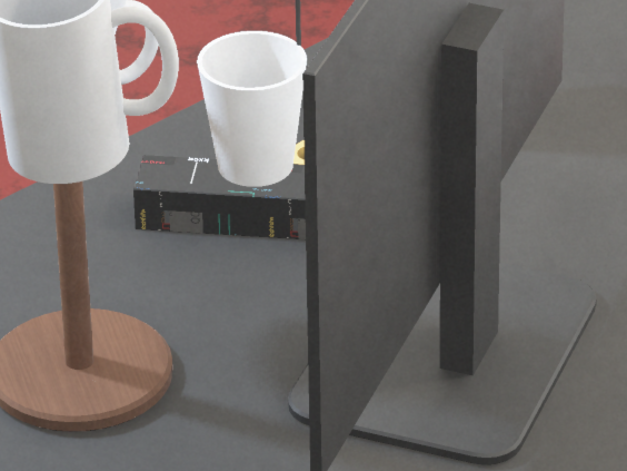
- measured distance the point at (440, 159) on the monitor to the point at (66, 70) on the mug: 0.37 m.
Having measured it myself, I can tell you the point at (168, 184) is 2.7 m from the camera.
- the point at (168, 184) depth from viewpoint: 2.7 m.
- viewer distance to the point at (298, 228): 2.7 m.
